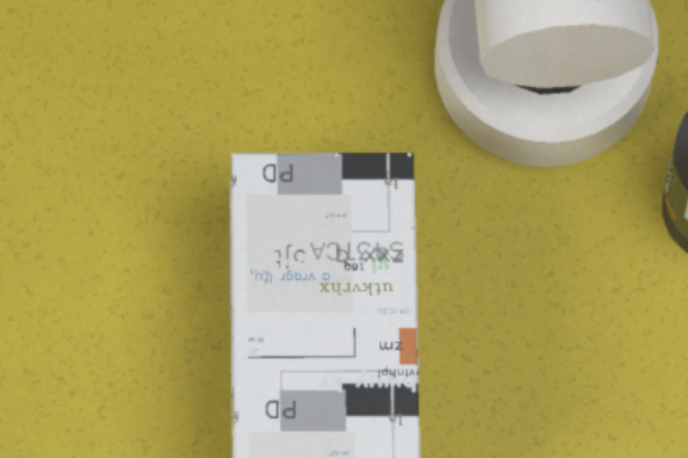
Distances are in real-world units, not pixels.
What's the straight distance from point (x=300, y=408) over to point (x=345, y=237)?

0.07 meters

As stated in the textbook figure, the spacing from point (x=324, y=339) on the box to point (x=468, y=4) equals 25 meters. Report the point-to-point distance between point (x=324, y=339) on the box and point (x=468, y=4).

About 0.16 meters, going by the photo. Is 25 meters a typo?

